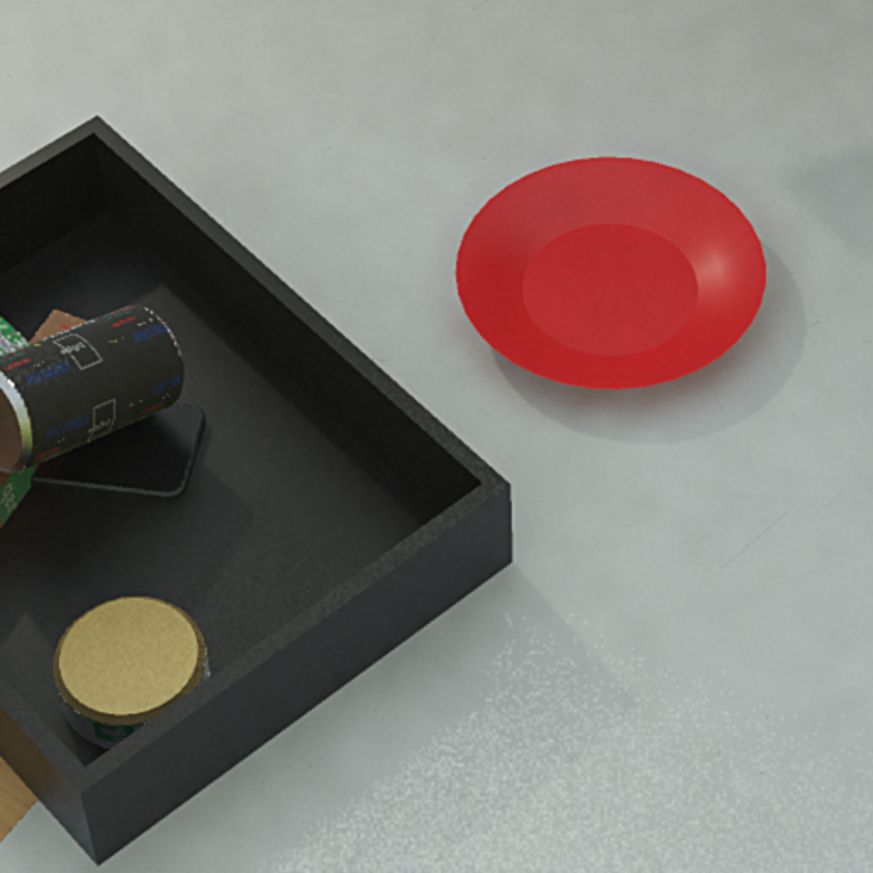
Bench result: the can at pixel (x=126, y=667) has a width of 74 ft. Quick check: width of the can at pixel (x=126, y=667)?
It looks closer to 0.3 ft, so I'd double-check that 74 ft.
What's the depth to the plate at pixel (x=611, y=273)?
5.9 ft.
